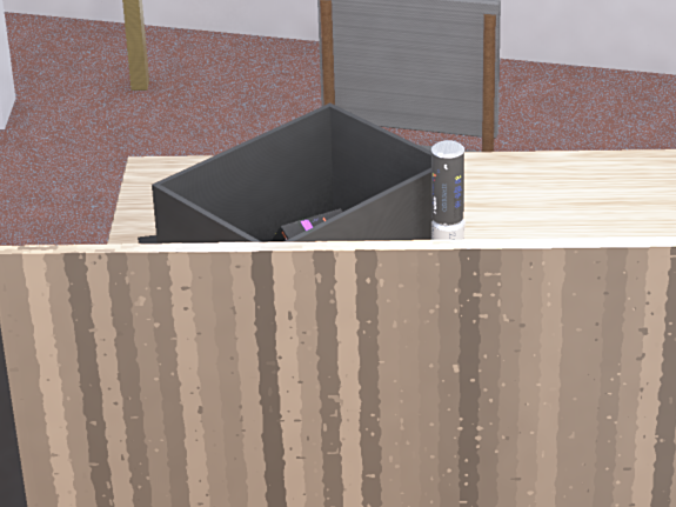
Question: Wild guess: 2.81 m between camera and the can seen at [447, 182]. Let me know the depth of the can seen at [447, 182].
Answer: The depth is 3.03 m.

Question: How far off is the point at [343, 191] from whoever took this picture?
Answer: I'd estimate 3.4 m.

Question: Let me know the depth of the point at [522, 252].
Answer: About 2.46 m from the camera.

